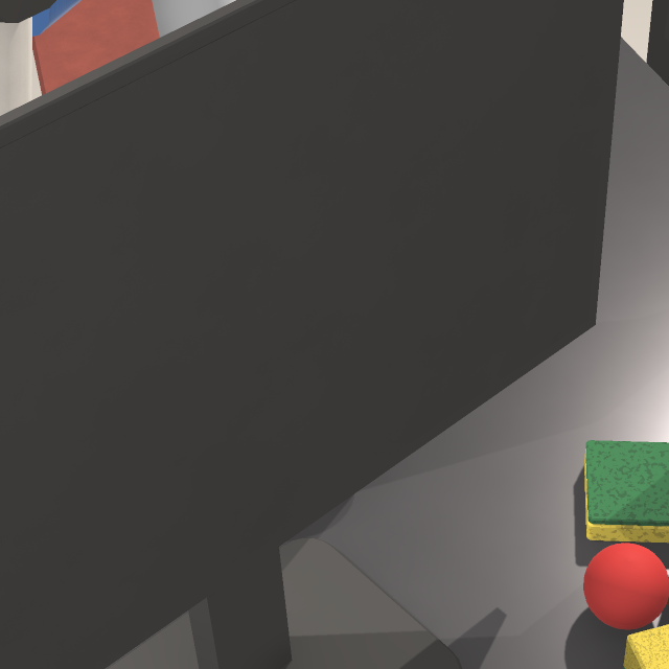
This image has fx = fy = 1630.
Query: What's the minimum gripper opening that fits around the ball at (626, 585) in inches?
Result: 2.2
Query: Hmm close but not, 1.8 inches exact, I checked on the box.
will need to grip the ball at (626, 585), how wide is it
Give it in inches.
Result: 1.8
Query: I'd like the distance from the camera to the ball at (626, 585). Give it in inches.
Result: 34.6
